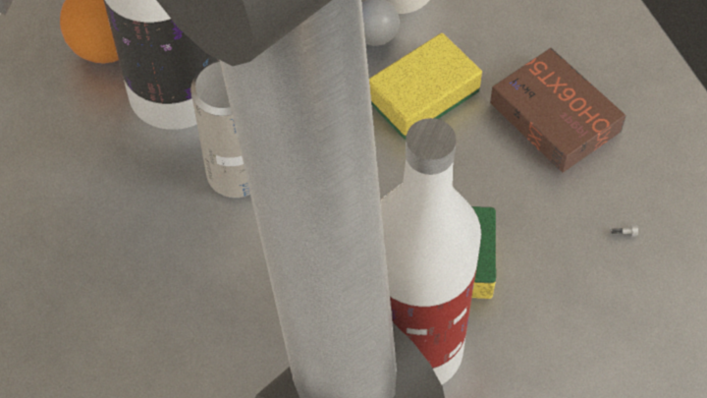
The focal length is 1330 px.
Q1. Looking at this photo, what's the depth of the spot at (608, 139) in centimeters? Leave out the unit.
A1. 116.3

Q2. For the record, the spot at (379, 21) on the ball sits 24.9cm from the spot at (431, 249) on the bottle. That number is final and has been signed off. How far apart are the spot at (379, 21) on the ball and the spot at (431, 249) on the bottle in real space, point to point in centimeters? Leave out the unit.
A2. 24.9

